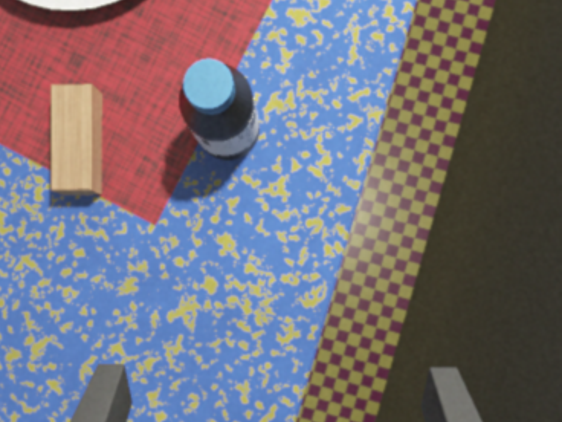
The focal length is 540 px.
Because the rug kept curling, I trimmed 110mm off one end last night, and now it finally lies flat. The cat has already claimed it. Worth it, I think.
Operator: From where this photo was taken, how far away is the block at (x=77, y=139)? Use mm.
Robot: Roughly 419 millimeters.
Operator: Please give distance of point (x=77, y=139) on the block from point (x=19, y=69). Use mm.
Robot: 90 millimeters or so.
